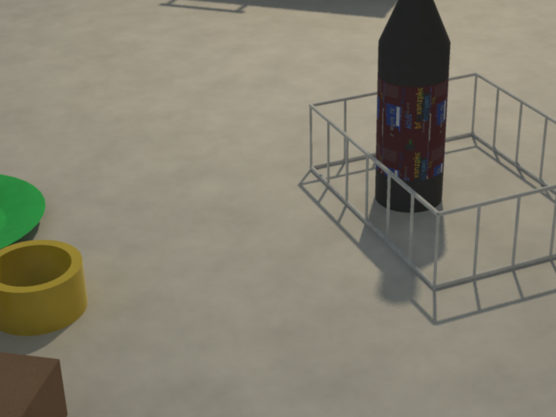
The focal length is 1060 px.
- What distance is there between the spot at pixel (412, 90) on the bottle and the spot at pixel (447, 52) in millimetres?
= 54
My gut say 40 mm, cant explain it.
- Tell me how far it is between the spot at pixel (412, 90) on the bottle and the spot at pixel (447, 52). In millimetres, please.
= 54
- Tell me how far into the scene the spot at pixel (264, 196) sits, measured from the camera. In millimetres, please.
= 1219
